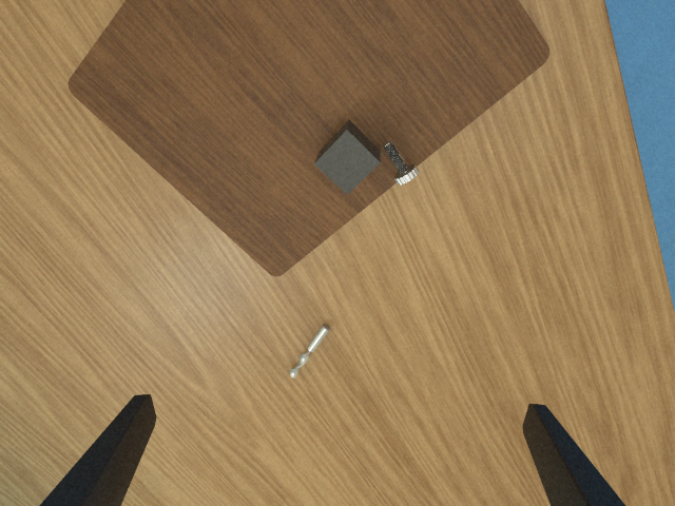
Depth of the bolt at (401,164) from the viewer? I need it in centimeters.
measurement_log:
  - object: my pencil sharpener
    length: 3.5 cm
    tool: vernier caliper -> 41.9 centimetres.
